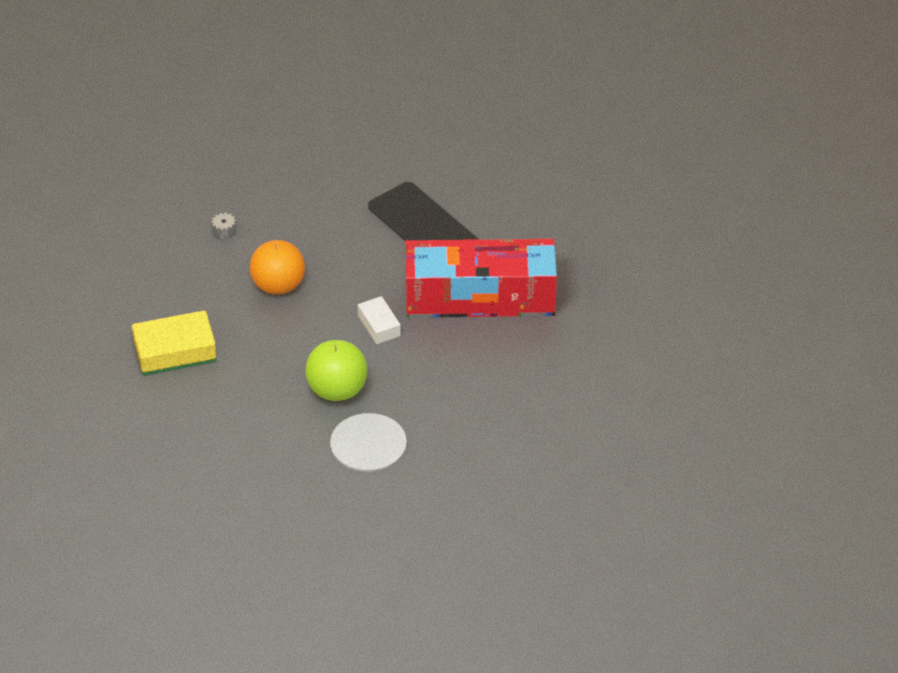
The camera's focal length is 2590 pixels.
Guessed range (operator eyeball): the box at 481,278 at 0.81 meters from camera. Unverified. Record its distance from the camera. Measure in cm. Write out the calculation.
Actual size: about 19.4 cm
Edge pixels: (406, 279), (555, 277)
Size in pixels = sqrt((555 - 406)^2 + (279 - 277)^2) = 149 px
Depth = focal length * actual size / size in pixels = 2590 * 19.4 / 149 = 337.2 cm
